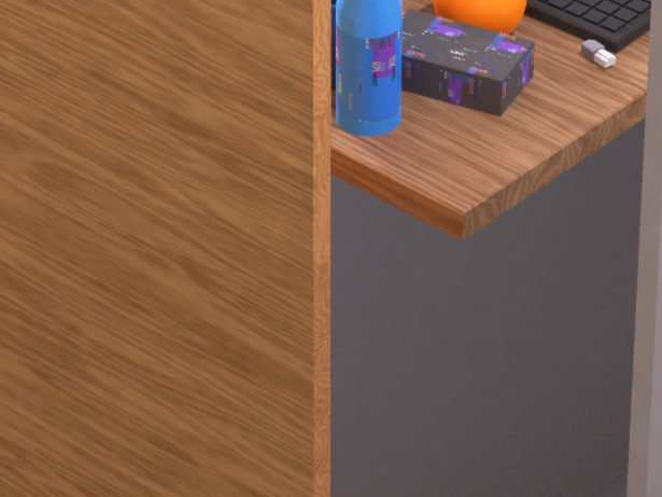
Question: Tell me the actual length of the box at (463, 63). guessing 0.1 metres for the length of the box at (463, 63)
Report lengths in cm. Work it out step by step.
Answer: Depth ≈ 362.0 cm
Edge pixels: (401, 48), (527, 81)
Apparent span = √((527 - 401)² + (81 - 48)²) = 130 px
Focal length ≈ 4250 px
Physical span = depth × apparent span / focal length = 362.0 × 130 / 4250 = 11.1 cm
